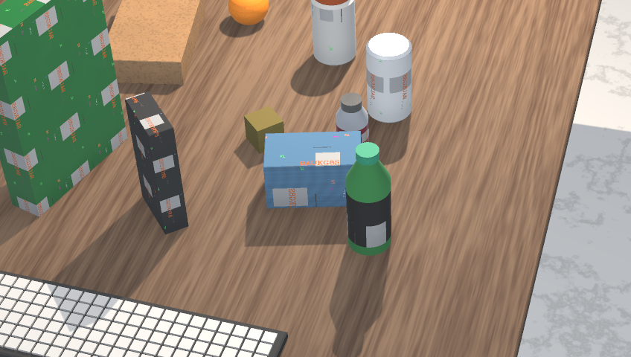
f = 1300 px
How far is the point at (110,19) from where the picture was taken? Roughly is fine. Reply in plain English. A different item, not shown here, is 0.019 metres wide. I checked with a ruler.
In camera coordinates, the point at (110,19) has a depth of 2.2 metres.
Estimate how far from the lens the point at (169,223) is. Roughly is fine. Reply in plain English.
The distance from the camera to the point at (169,223) is 1.8 metres.
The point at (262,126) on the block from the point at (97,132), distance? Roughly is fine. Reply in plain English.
Straight-line distance, the point at (262,126) on the block to the point at (97,132): 0.2 metres.
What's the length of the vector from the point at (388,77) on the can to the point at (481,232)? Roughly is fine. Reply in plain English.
A straight line from the point at (388,77) on the can to the point at (481,232) would be 0.3 metres long.
